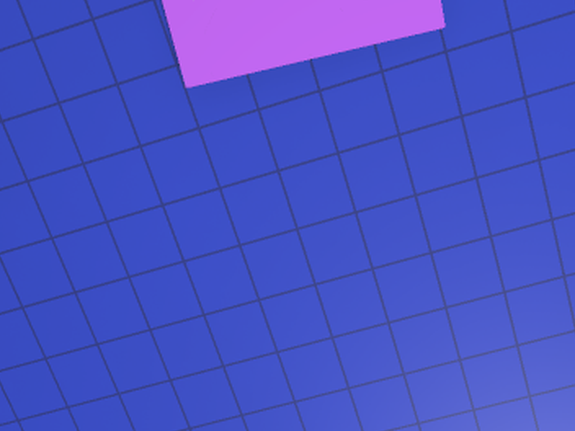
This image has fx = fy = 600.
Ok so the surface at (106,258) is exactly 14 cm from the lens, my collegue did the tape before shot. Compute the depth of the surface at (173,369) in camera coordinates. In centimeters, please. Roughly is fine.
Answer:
14 cm
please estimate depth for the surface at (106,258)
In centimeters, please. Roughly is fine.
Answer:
14 cm
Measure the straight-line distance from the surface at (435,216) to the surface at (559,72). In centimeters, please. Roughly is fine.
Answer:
4 cm
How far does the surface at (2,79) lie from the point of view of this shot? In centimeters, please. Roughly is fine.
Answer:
13 cm
